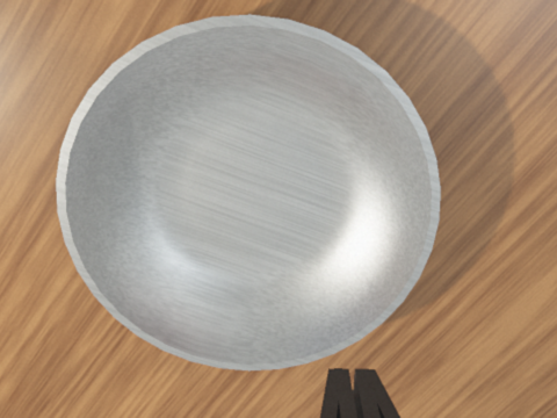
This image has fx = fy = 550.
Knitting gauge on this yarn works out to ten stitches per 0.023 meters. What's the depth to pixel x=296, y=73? around 0.187 meters
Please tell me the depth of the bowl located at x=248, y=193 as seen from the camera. around 0.211 meters
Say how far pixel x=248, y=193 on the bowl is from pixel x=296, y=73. around 0.05 meters
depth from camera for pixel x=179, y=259 around 0.22 meters
